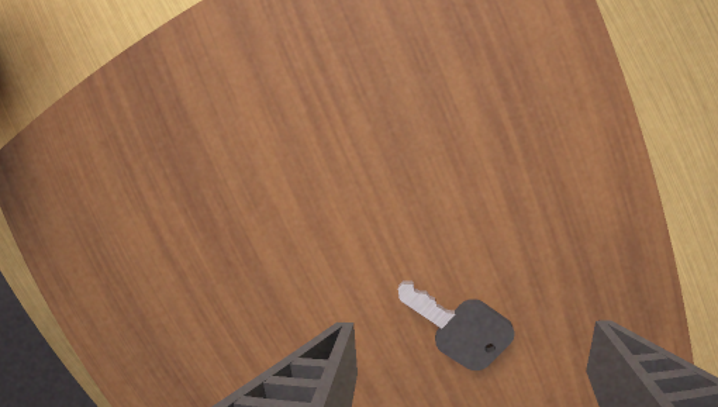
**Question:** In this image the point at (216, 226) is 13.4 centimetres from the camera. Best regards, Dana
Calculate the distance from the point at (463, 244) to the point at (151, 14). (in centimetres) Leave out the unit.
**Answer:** 10.9

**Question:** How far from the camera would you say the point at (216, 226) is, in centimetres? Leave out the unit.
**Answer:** 13.4

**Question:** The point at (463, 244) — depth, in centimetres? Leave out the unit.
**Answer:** 12.5

